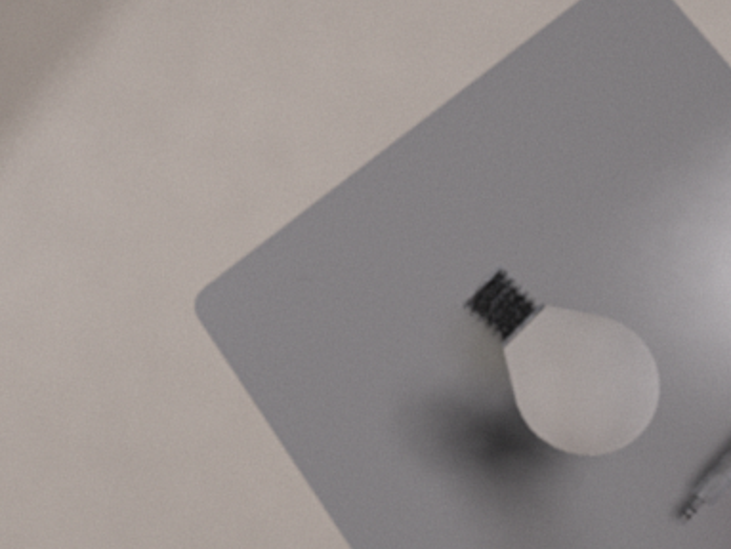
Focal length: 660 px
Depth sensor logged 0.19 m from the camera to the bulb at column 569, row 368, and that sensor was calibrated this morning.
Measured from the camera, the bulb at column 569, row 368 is 0.19 m away.
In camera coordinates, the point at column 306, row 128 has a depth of 0.26 m.
